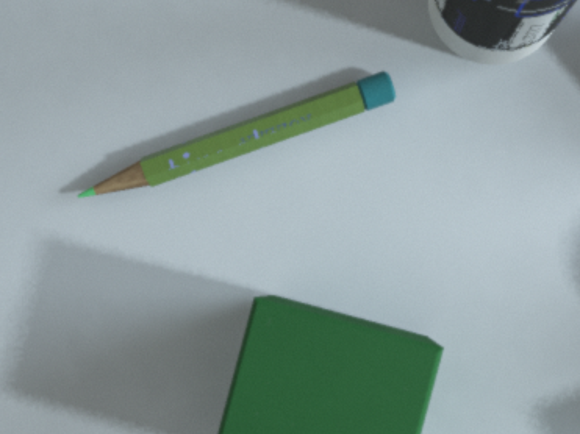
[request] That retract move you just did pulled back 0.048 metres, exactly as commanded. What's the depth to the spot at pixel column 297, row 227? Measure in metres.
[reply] 0.254 metres.
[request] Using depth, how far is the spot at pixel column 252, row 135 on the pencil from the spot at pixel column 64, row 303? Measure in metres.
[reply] 0.083 metres.
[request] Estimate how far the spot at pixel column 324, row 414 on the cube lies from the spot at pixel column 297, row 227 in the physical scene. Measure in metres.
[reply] 0.074 metres.
